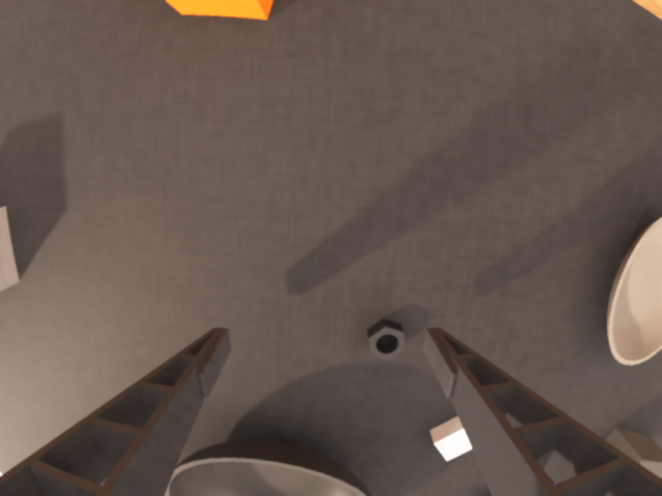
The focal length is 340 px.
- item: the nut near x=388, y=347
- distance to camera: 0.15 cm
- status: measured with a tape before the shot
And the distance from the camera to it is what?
I think there's been a mix-up: it looks like 0.153 m, not 0.15 cm.
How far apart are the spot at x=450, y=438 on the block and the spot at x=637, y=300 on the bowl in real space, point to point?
0.144 m
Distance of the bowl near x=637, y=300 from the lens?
0.147 m
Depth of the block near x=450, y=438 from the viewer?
0.161 m
